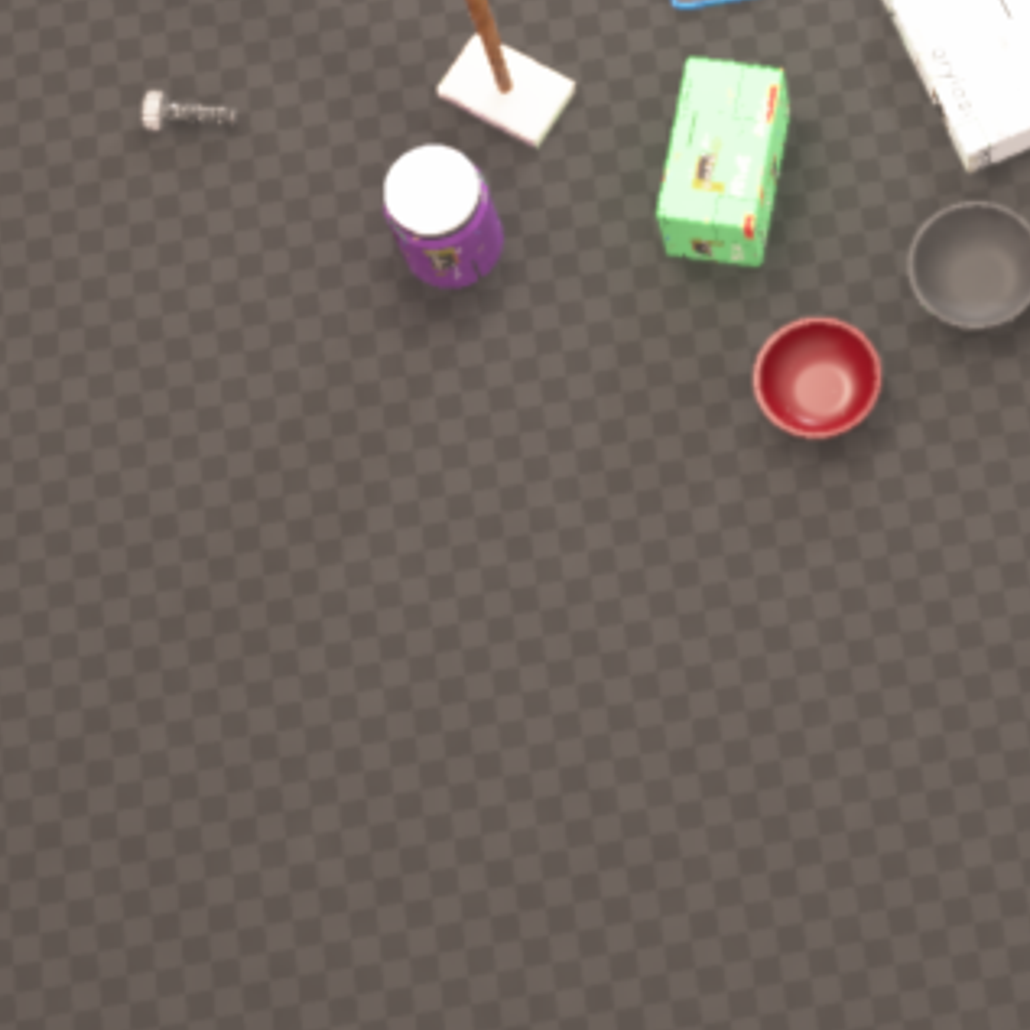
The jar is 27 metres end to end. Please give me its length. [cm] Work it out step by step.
27 metres can't be right, so I'll go by the picture.
Depth ≈ 245.5 cm
Opposite edges: (415, 150), (467, 280)
Size in pixels = √((467 - 415)² + (280 - 150)²) = 140 px
Focal length ≈ 3540 px
Physical size = depth × size in pixels / focal length = 245.5 × 140 / 3540 = 9.7 cm
